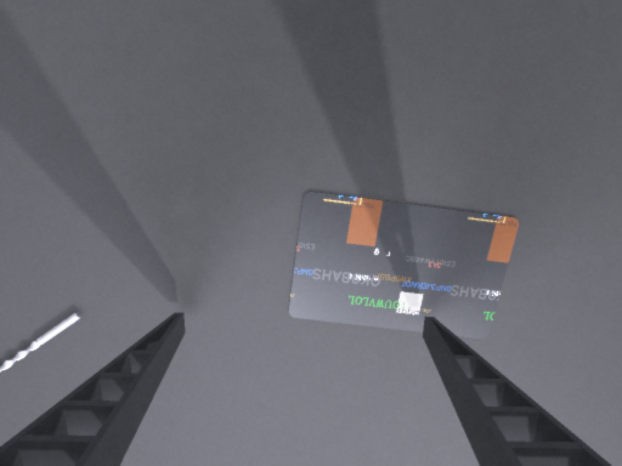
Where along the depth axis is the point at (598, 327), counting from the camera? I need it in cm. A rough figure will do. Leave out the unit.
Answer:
18
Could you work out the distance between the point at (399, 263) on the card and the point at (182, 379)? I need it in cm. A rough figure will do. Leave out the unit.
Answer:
11
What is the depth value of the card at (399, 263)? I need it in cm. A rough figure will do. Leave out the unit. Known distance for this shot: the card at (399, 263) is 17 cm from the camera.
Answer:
17
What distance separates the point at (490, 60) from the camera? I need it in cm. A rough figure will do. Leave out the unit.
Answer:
15
